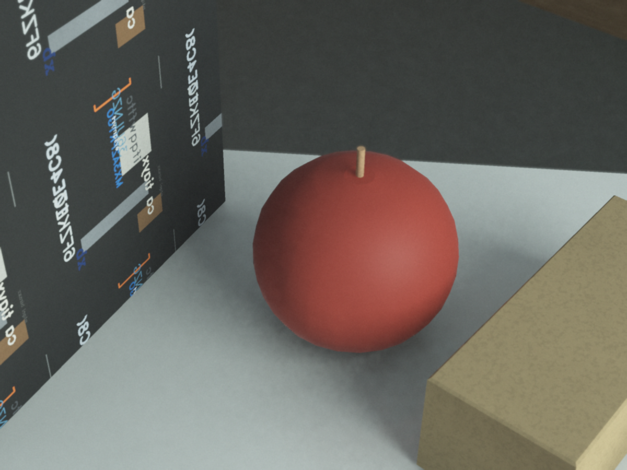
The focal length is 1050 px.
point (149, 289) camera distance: 15 inches.
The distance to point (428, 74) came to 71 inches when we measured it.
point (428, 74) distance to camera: 71 inches.
